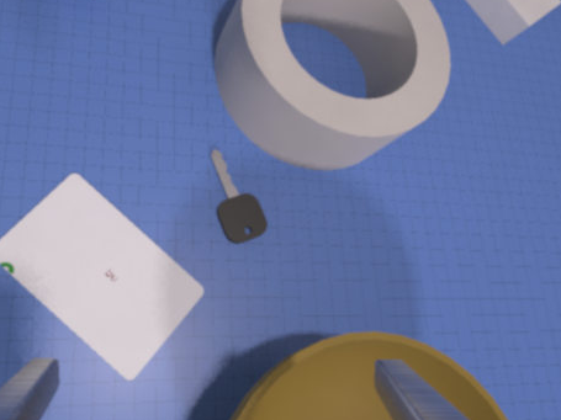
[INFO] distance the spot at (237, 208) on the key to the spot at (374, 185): 0.085 metres
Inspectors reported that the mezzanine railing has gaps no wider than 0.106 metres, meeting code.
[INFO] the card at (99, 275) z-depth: 0.224 metres
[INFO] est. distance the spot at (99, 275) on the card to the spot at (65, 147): 0.065 metres
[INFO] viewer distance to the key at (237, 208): 0.257 metres
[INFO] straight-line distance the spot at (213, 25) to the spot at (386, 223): 0.149 metres
